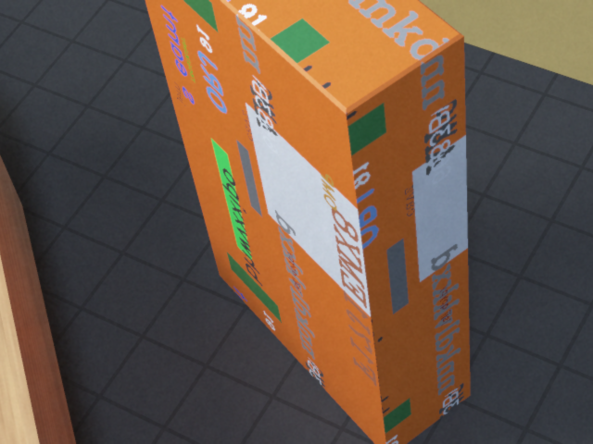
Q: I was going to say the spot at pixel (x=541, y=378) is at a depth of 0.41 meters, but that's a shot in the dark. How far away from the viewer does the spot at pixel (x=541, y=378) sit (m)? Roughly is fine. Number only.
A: 0.47
